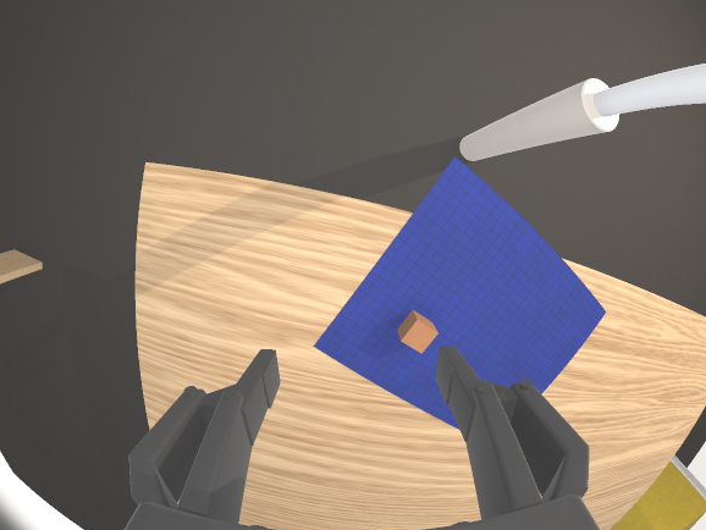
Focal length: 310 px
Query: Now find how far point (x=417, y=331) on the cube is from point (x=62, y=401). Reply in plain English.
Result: That's roughly 91.8in.
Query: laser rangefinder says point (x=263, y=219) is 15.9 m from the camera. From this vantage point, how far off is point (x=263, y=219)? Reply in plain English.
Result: That 15.9 m doesn't fit this picture. I'd estimate 15.9in.
